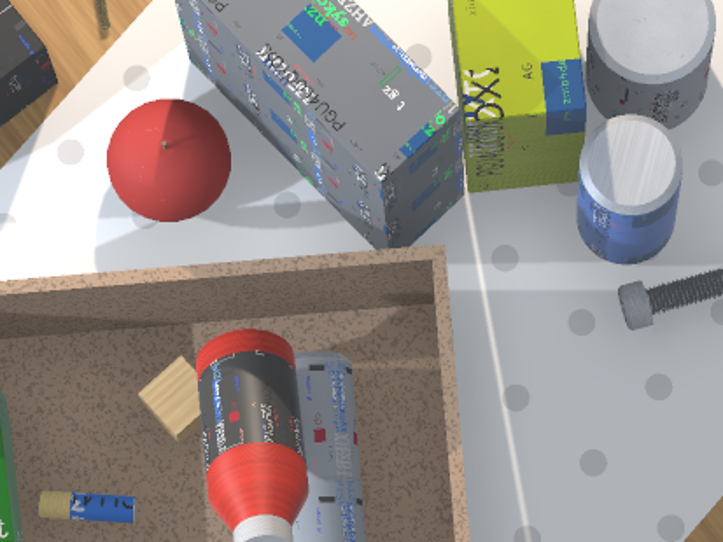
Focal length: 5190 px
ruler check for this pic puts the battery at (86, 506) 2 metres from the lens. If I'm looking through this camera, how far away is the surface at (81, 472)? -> approx. 2.01 metres
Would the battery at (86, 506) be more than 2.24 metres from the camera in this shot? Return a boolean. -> false
